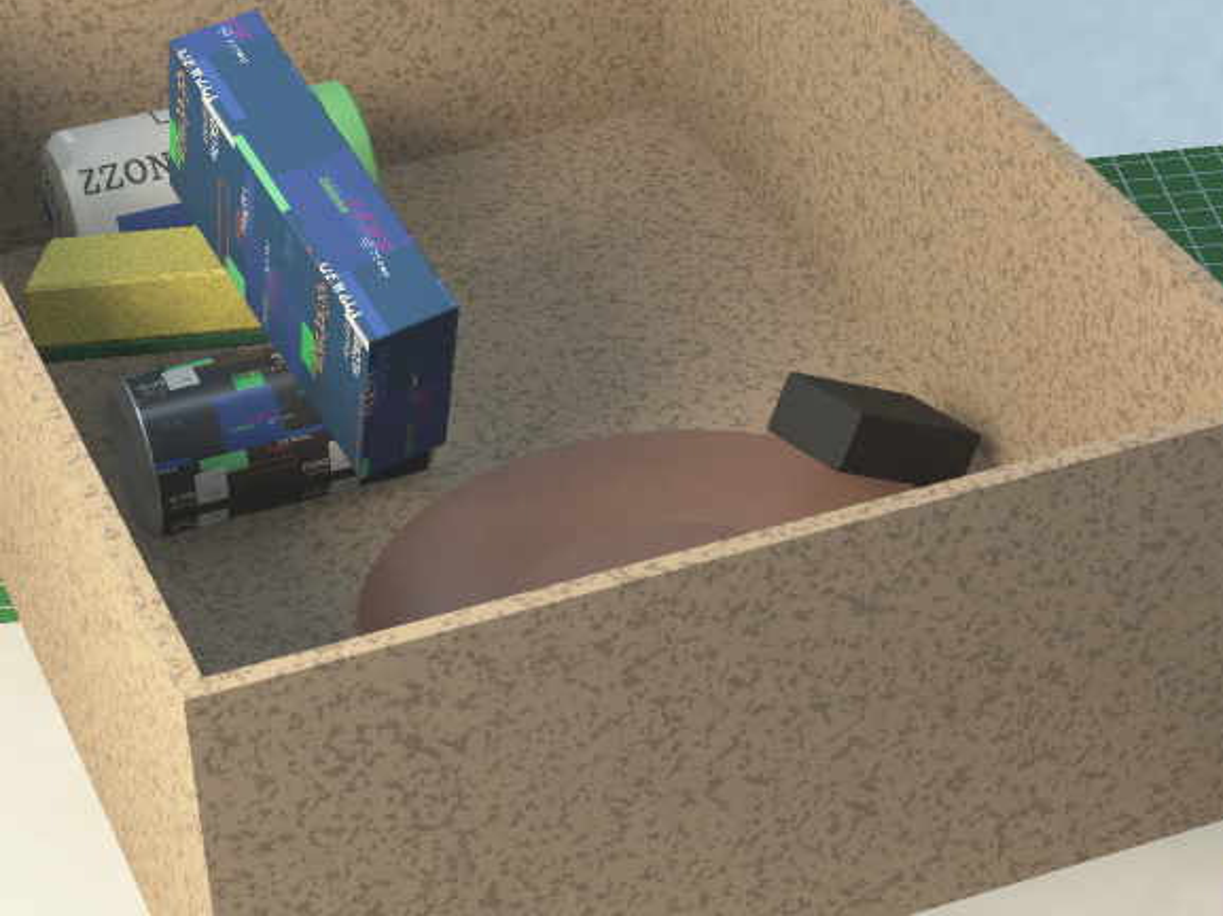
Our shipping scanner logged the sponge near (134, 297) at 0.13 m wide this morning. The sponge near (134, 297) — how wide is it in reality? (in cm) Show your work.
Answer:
Actual size ≈ 13.0 cm (your figure)
No estimate is needed, so the answer is 13.0 cm.
